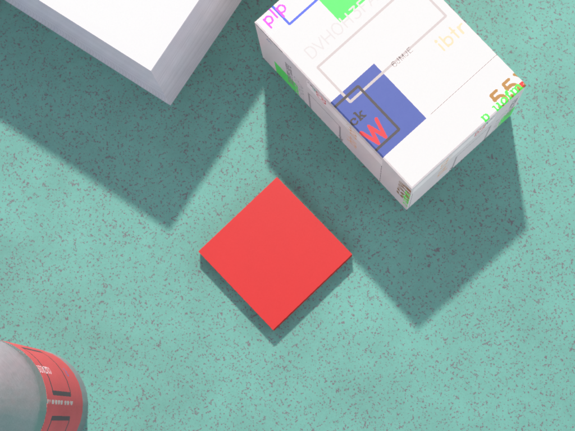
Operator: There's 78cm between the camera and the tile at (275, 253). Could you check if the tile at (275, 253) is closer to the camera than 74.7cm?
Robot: No.
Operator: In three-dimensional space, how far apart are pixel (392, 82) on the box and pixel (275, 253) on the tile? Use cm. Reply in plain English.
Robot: 12.6cm
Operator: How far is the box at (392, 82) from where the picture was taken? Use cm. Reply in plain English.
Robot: That's 72.7cm.
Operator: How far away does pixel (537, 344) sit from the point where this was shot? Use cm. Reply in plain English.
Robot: 77.4cm.
